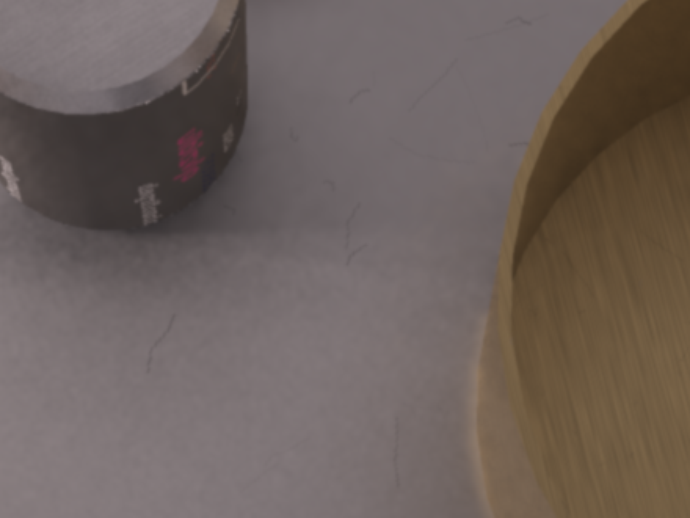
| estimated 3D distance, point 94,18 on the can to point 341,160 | 0.12 meters. |
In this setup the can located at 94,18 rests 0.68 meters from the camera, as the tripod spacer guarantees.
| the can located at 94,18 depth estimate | 0.68 meters. |
